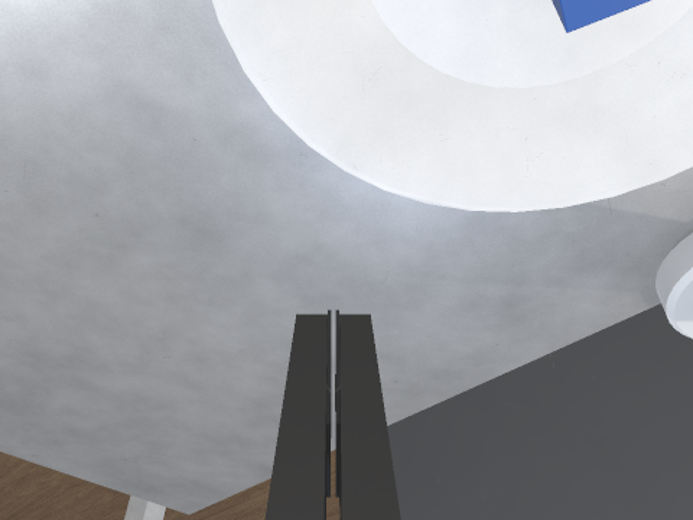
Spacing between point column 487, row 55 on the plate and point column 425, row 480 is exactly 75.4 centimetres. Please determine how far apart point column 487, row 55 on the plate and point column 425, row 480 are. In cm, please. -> 75.4 centimeters
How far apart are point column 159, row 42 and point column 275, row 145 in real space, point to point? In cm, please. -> 7.2 centimeters
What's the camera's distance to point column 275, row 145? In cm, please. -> 30.6 centimeters
